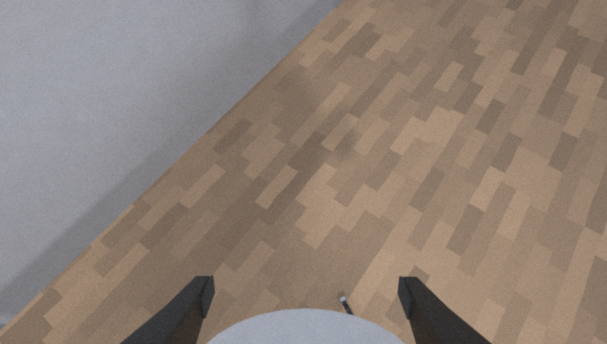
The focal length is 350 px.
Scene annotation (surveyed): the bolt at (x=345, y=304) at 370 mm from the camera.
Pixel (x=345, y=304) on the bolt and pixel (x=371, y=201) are 130 mm apart.
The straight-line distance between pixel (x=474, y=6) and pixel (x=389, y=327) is 556 mm.
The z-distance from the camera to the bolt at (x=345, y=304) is 370 mm.
